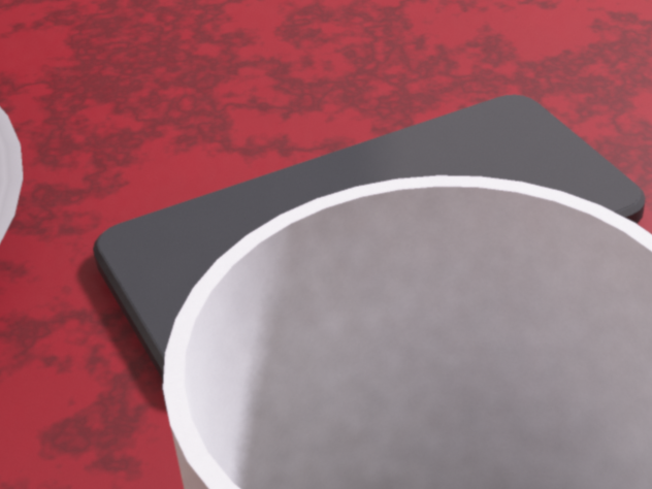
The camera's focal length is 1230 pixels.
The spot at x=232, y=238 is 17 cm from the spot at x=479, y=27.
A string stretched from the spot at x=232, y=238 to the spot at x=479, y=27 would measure 17 cm.
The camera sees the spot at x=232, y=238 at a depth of 39 cm.
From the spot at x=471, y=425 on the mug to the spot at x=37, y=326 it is 16 cm.
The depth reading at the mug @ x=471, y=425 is 28 cm.
